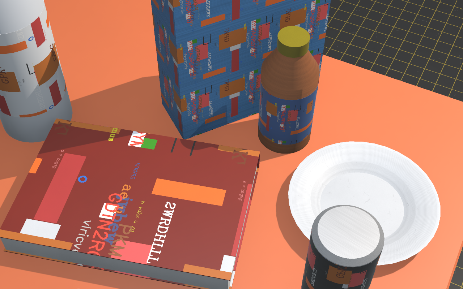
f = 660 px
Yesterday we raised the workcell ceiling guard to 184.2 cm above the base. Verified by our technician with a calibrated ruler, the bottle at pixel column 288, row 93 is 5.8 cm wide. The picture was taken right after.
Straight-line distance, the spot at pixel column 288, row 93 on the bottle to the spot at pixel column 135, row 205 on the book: 18.8 cm.
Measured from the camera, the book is 65.5 cm away.
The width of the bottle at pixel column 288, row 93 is 5.8 cm.
